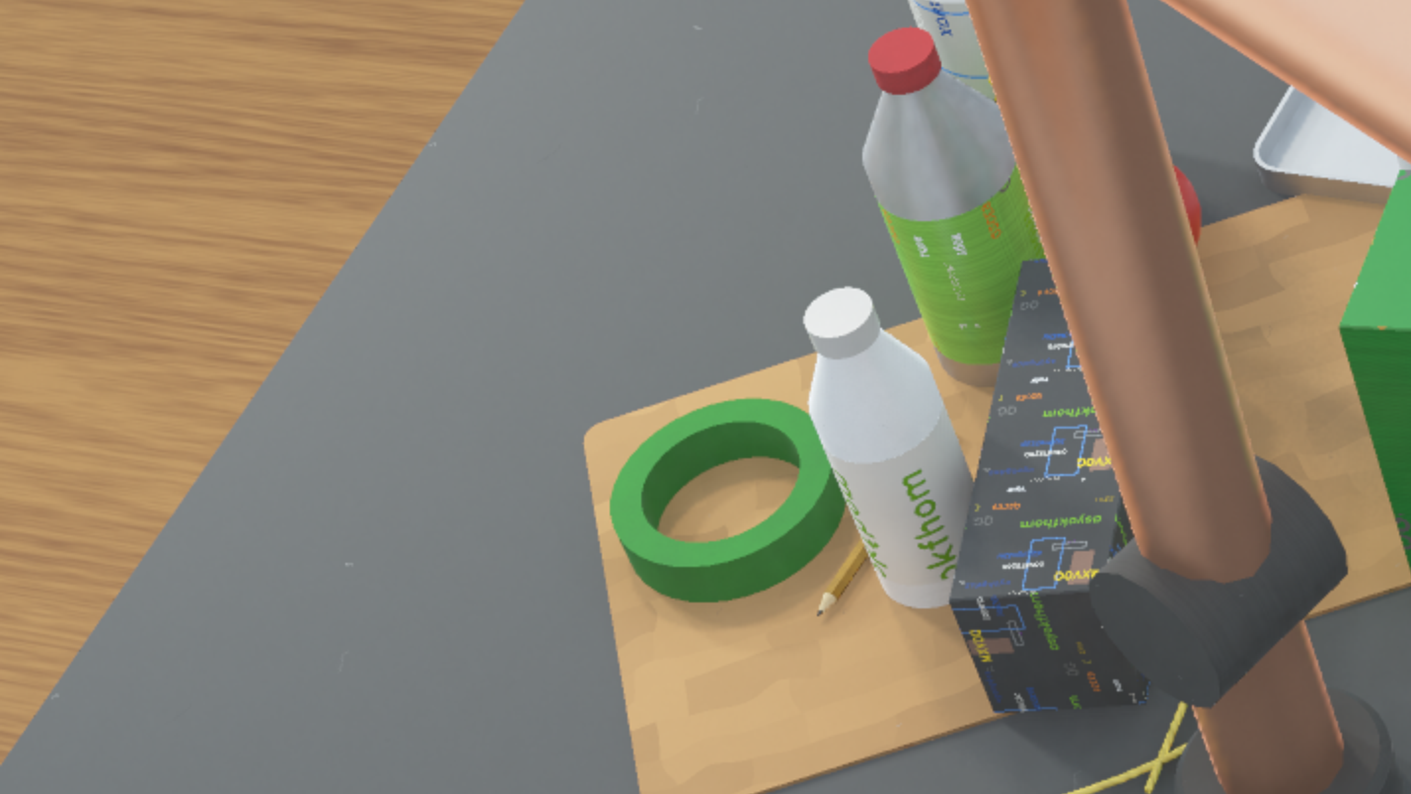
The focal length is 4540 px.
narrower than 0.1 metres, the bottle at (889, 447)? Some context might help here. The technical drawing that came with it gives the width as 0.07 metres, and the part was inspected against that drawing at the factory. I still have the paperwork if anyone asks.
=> yes
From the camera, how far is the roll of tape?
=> 2.66 metres
